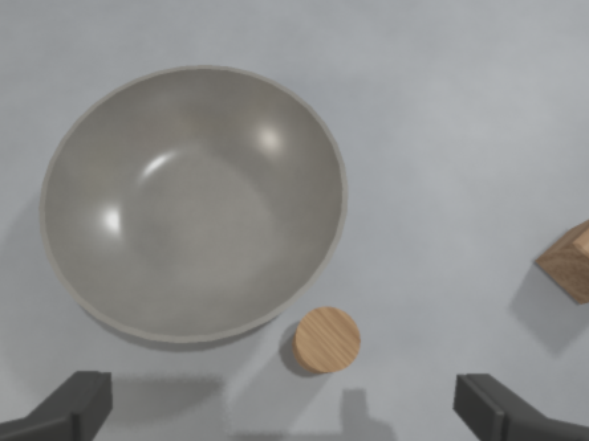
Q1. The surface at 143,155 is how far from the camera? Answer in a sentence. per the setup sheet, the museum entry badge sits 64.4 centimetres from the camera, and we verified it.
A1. It's about 24.5 centimetres away.

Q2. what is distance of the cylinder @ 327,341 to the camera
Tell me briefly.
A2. Looks like 18 centimetres.

